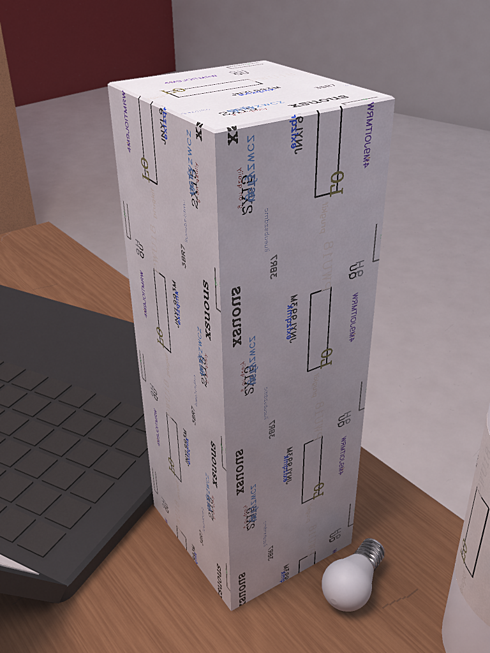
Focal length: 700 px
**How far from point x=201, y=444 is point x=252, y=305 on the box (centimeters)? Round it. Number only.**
7

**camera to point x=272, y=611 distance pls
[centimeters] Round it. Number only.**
31

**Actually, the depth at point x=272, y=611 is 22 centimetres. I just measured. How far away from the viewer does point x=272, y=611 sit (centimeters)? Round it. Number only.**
22

